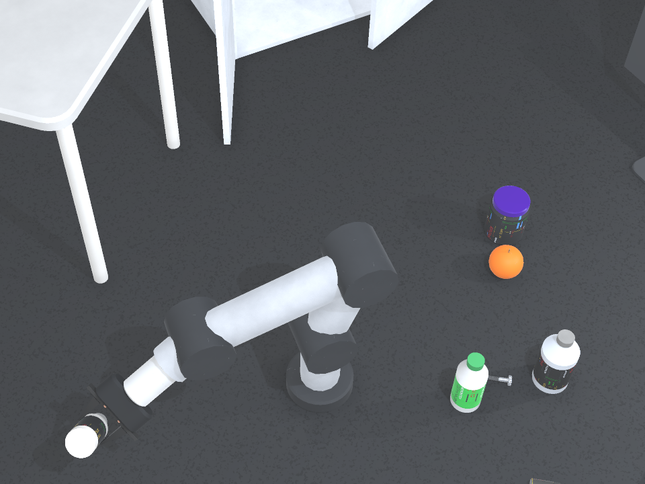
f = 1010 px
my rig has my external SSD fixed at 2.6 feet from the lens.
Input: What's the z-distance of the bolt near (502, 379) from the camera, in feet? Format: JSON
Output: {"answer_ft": 6.1}
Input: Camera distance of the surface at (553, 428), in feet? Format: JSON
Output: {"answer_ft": 6}
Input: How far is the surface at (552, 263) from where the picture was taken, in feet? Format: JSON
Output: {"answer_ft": 6.7}
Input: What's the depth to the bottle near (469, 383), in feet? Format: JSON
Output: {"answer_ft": 5.8}
